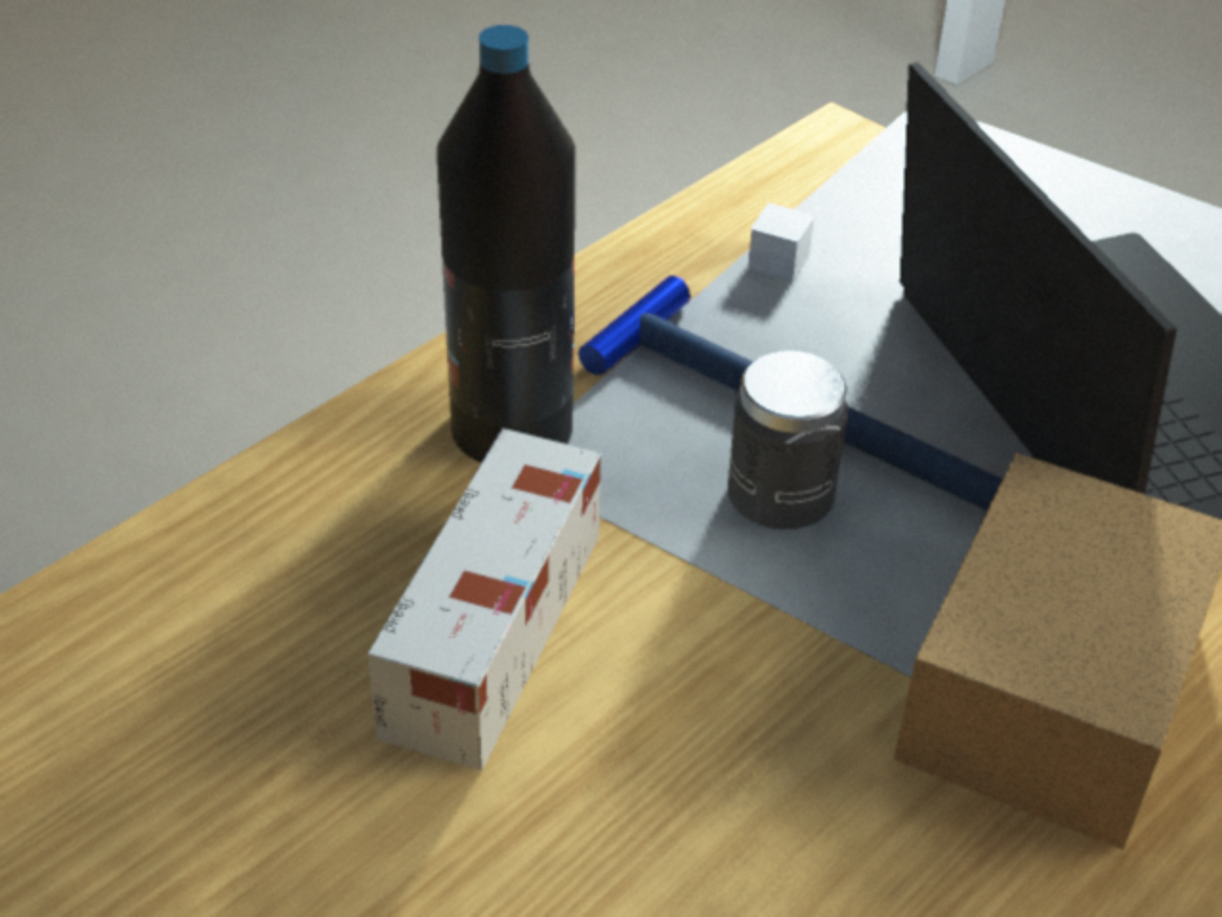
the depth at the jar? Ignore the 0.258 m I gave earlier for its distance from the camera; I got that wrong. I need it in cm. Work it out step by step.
Physical size ≈ 7.2 cm
Endpoints: (731, 433), (841, 447)
Size in pixels = √((841 - 731)² + (447 - 433)²) = 111 px
Focal length ≈ 1710 px
Distance from the camera = focal length × physical size / size in pixels = 1710 × 7.2 / 111 = 110.9 cm
